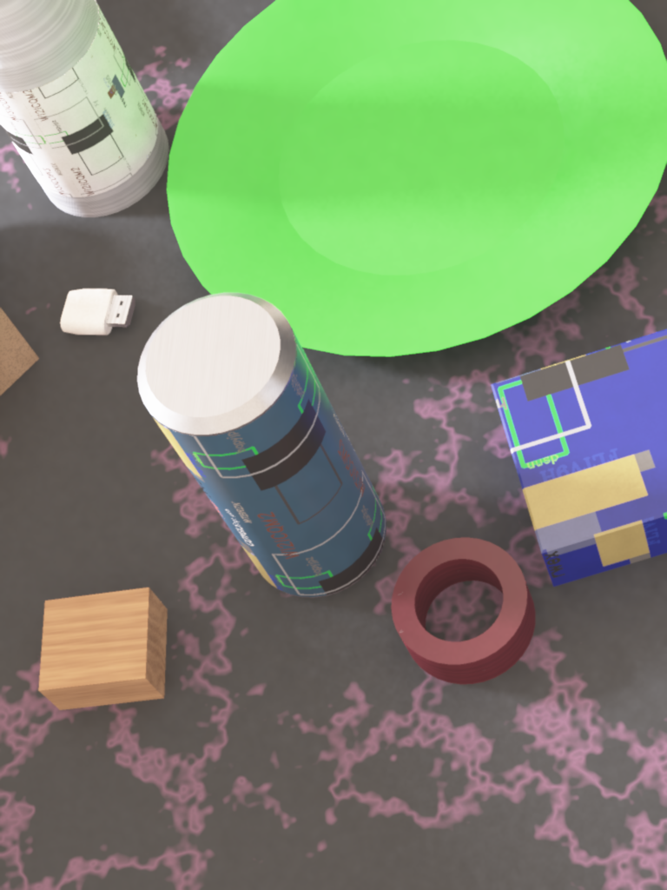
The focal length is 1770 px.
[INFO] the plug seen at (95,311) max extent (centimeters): 3.1
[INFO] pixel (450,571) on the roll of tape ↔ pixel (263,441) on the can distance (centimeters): 11.3
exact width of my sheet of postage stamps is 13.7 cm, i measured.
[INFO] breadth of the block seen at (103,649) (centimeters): 4.6
